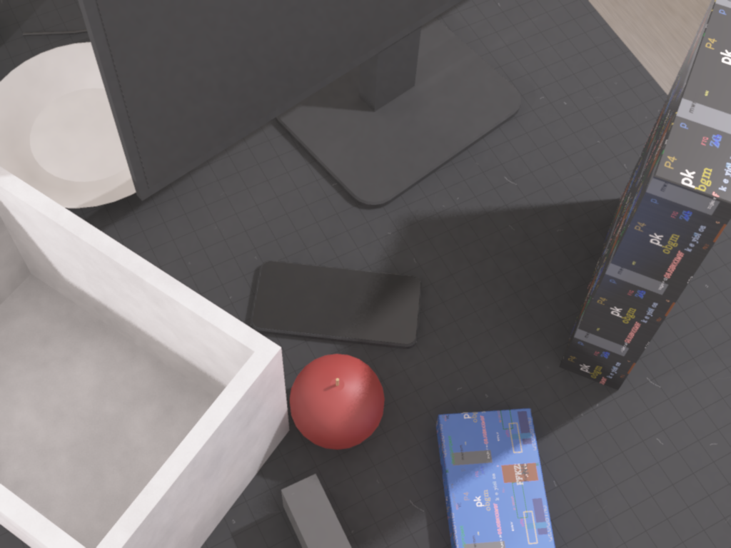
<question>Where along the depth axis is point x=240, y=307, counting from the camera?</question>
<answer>0.926 m</answer>
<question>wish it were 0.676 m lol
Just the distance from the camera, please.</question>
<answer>0.926 m</answer>
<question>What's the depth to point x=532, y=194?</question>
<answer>0.997 m</answer>
